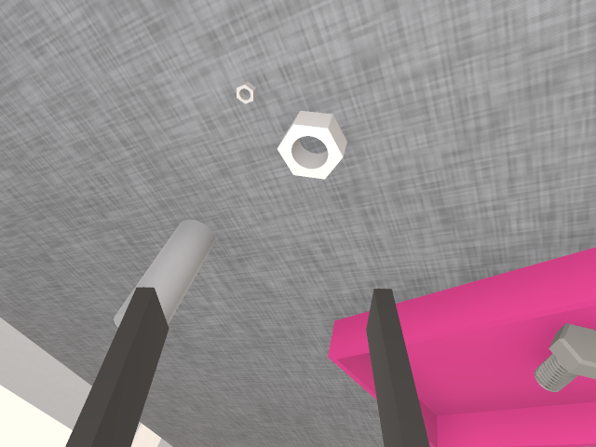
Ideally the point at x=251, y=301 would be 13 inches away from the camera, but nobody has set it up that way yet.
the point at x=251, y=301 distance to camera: 13.5 inches
